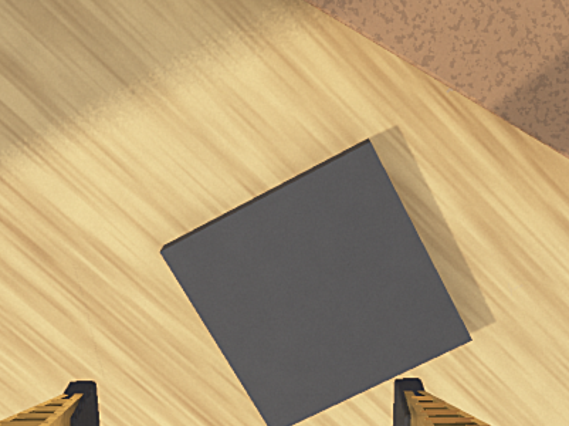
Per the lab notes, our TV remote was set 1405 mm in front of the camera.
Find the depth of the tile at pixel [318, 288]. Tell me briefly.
The depth is 234 mm.
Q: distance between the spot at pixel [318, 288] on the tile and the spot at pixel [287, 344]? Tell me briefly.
It's about 23 mm.
